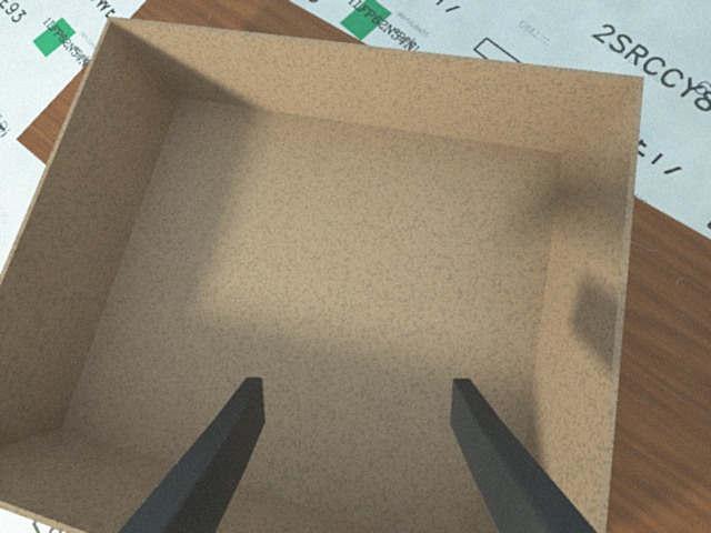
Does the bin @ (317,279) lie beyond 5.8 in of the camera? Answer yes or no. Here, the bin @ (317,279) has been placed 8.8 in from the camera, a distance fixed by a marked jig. Yes
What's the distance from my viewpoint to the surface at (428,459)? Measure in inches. 7.7 in
